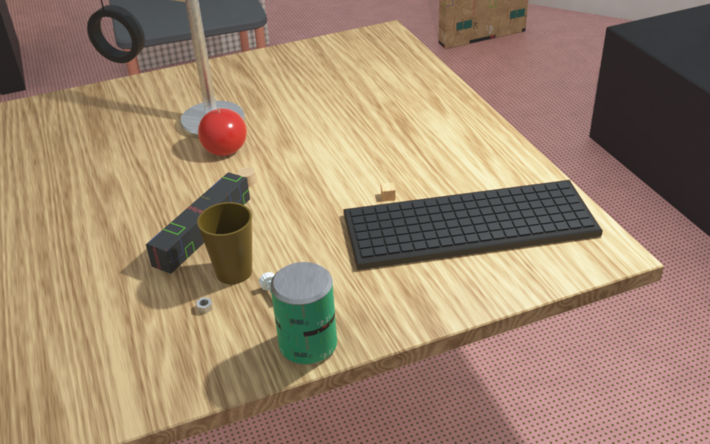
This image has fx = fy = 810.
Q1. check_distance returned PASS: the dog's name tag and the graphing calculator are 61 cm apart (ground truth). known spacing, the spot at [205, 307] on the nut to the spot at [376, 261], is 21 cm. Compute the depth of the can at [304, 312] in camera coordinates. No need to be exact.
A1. ~81 cm

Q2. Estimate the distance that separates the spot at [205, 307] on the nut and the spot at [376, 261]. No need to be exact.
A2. 21 cm

